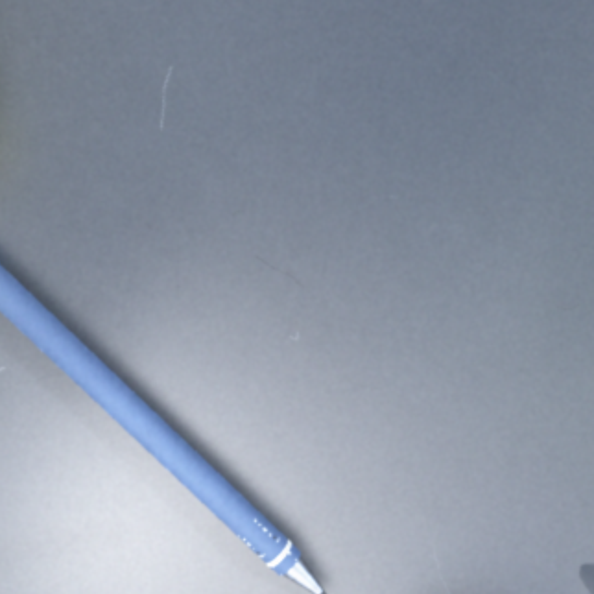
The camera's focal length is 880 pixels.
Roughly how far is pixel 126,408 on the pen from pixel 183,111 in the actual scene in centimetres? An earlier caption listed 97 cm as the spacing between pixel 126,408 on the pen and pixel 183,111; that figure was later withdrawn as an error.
A string stretched from pixel 126,408 on the pen to pixel 183,111 would measure 6.7 cm.
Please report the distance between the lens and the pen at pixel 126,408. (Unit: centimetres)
The distance between the lens and the pen at pixel 126,408 is 19.4 cm.
